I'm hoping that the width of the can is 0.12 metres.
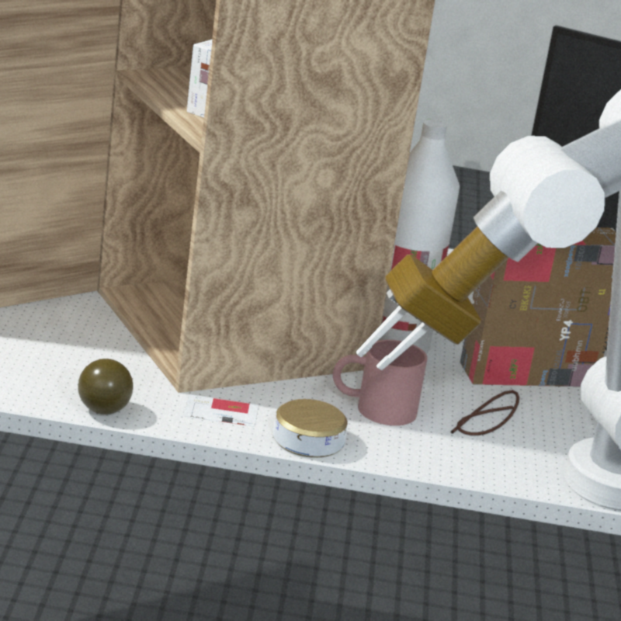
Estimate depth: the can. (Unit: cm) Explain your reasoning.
True size ≈ 8.3 cm
Endpoints: (274, 423), (345, 433)
Apparent size = √((345 − 274)² + (433 − 423)²) = 72 px
Focal length ≈ 1610 px
Distance from the camera = focal length × true size / apparent size = 1610 × 8.3 / 72 = 185.6 cm
